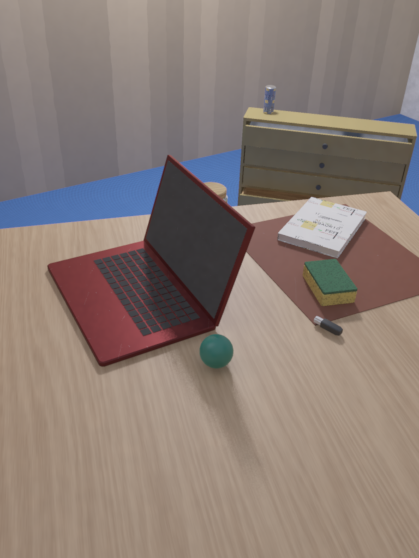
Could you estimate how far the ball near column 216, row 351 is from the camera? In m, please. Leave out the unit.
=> 0.891
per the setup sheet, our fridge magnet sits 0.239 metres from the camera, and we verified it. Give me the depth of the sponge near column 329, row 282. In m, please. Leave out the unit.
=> 1.076
